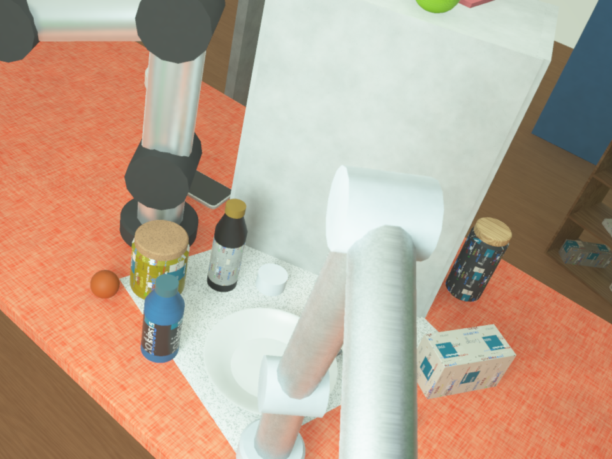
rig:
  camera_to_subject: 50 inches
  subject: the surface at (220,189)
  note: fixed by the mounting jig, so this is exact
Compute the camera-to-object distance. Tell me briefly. 50 inches.
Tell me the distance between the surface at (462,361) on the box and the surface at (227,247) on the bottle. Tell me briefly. Straight line: 15.2 inches.
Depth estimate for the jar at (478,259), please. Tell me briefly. The camera is 44.1 inches from the jar at (478,259).
